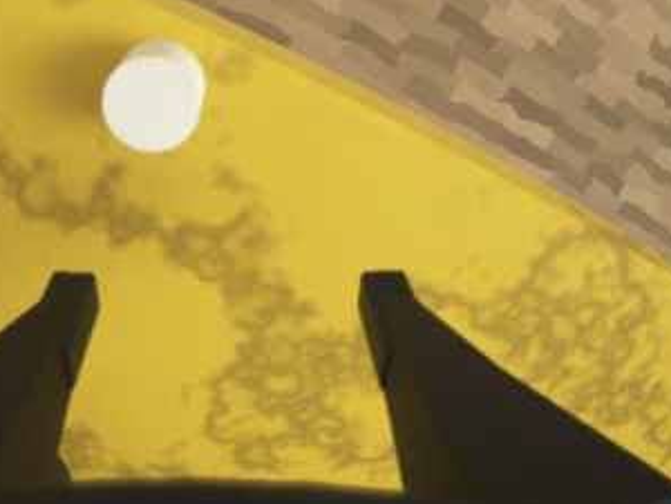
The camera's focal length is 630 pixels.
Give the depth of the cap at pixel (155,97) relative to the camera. Approx. 113 mm.
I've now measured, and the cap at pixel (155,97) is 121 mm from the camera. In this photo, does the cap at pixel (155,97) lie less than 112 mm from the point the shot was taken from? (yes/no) No.
